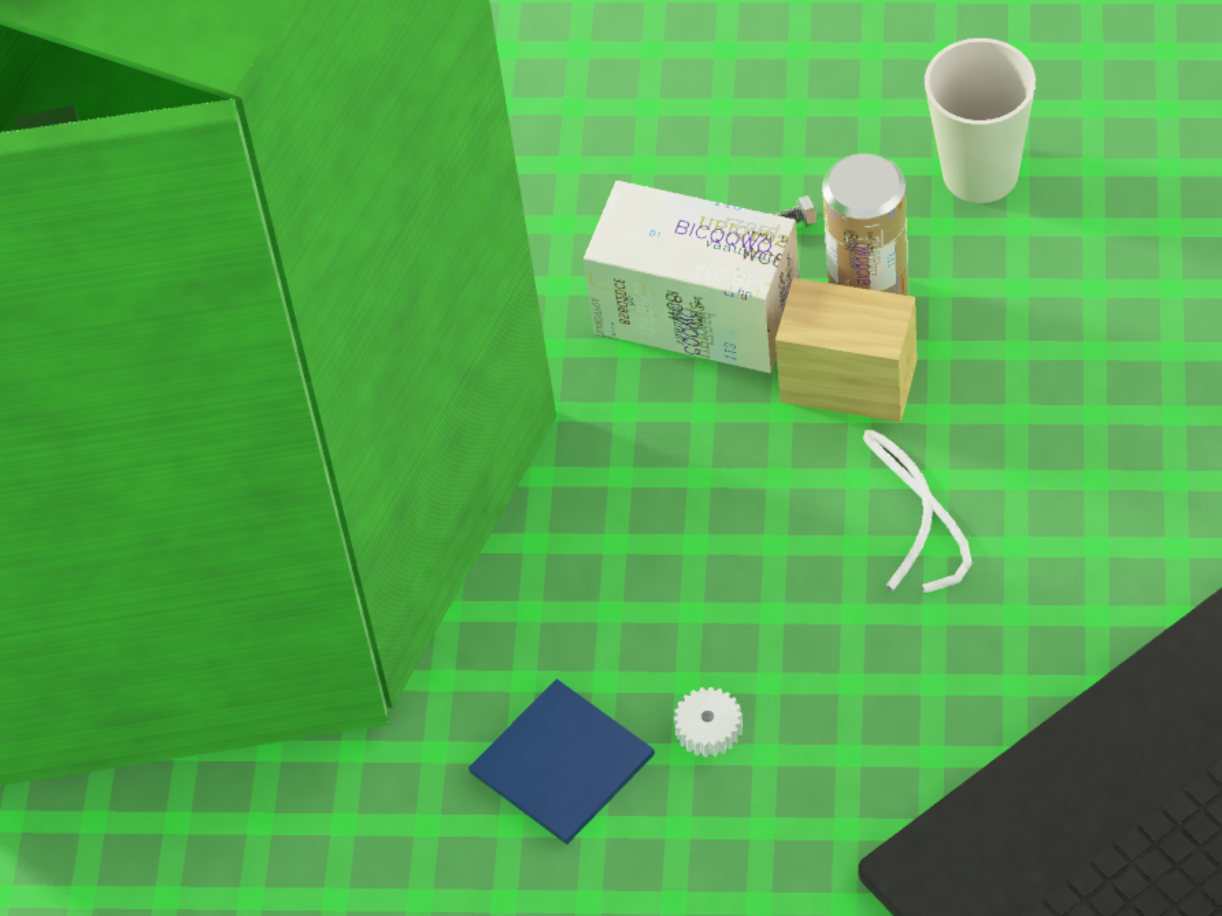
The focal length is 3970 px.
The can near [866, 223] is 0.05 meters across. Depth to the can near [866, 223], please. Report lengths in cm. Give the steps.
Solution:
Real size: about 5.0 cm (your figure)
Edge pixels: (825, 226), (905, 223)
Size in pixels = sqrt((905 - 825)^2 + (226 - 223)^2) = 80 px
Distance from the camera = focal length * real size / size in pixels = 3970 * 5.0 / 80 = 248.1 cm
